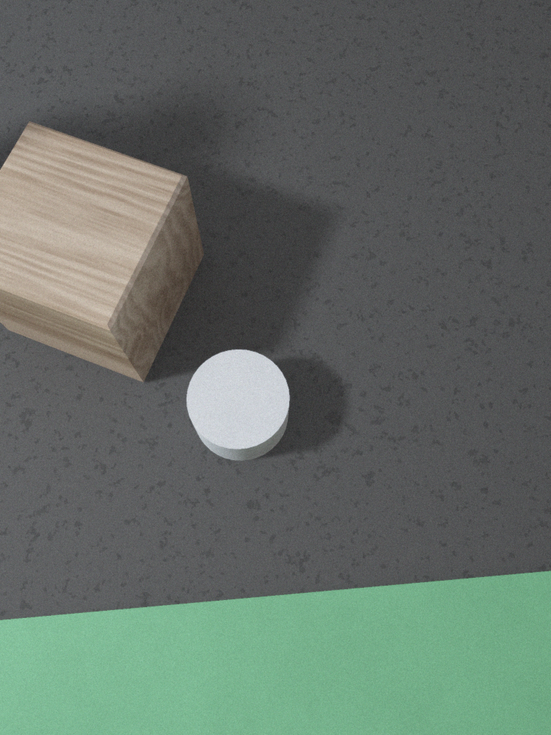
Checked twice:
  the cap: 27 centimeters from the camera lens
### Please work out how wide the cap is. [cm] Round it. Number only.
4

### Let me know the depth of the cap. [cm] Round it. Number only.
27

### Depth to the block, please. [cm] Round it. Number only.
25

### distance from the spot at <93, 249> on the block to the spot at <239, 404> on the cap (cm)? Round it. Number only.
8

